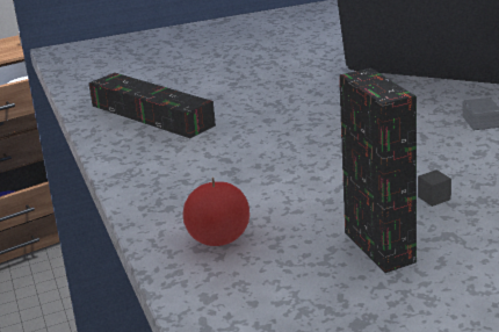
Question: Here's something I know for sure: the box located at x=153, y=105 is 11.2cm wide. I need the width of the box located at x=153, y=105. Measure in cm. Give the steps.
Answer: Physical size = 11.2 cm (as stated)
Answer: 11.2 cm
